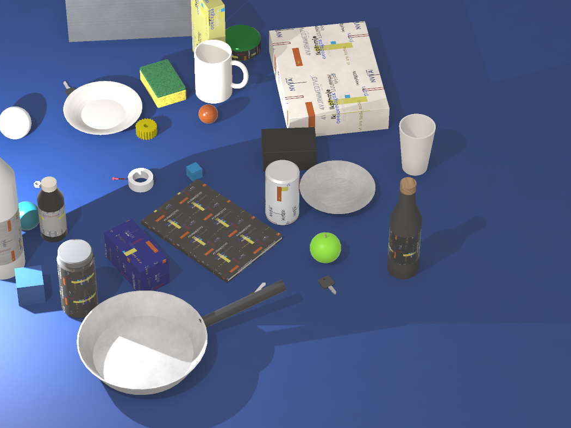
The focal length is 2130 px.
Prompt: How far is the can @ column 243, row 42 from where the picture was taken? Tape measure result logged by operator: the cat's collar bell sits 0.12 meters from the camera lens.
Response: Roughly 4.51 meters.

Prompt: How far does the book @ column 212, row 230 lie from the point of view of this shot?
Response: 4.16 meters, roughly.

